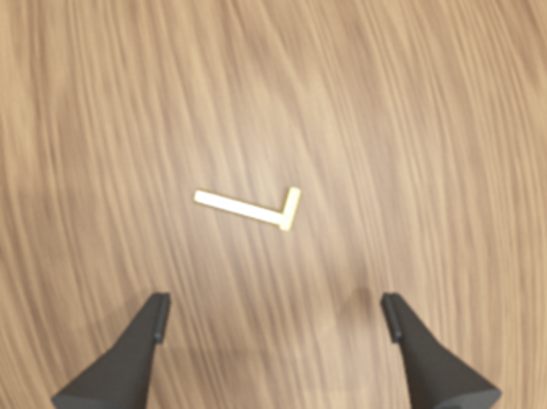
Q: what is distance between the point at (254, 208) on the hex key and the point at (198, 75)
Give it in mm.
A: A straight line from the point at (254, 208) on the hex key to the point at (198, 75) would be 60mm long.
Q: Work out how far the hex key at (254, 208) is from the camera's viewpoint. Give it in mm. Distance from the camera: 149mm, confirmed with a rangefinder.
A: The camera sees the hex key at (254, 208) at a depth of 149mm.
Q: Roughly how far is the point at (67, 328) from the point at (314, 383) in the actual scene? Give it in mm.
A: A straight line from the point at (67, 328) to the point at (314, 383) would be 114mm long.
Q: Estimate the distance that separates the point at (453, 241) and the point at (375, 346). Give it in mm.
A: Going straight from the point at (453, 241) to the point at (375, 346) covers 59mm.
